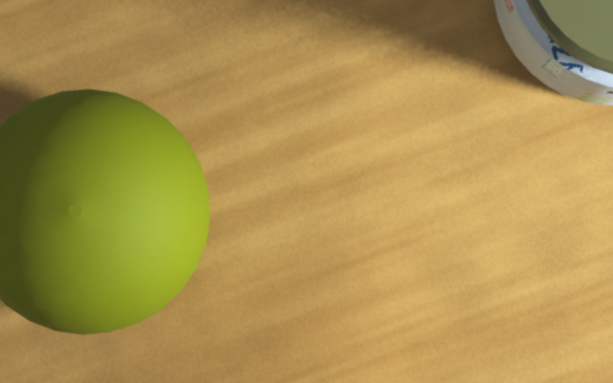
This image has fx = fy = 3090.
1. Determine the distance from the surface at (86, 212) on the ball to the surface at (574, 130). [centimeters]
~14.9 centimeters.
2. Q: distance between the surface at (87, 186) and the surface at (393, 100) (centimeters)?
~10.7 centimeters.
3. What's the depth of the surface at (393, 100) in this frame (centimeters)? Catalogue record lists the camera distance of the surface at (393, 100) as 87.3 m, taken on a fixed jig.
About 87.3 centimeters, going by the photo. Is 87.3 m a typo?
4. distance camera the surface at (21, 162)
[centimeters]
~81.5 centimeters.
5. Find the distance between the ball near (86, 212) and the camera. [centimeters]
~80.8 centimeters.
